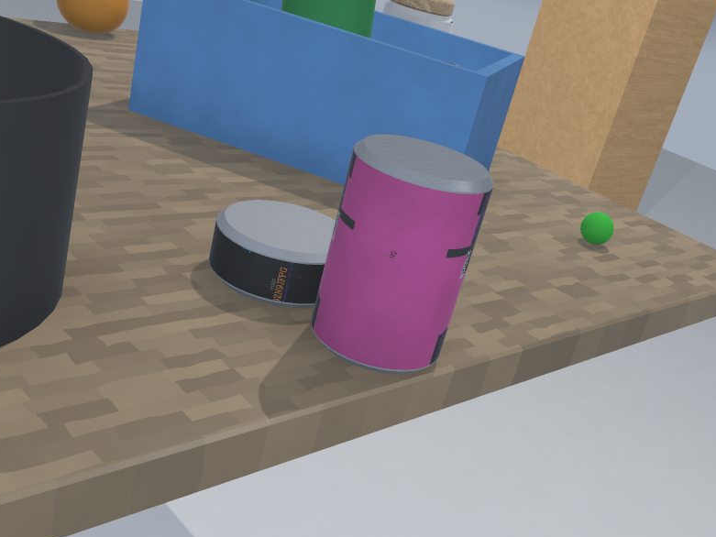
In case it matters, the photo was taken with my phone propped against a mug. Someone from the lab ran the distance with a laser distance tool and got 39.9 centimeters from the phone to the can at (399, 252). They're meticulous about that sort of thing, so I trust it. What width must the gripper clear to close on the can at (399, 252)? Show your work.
Distance = 39.9 cm (as stated)
Edge pixels: (330, 238), (465, 272)
Size in the image = √((465 - 330)² + (272 - 238)²) = 139 px
Focal length ≈ 860 px
Real size = distance · size in the image / focal length = 39.9 · 139 / 860 = 6.4 cm
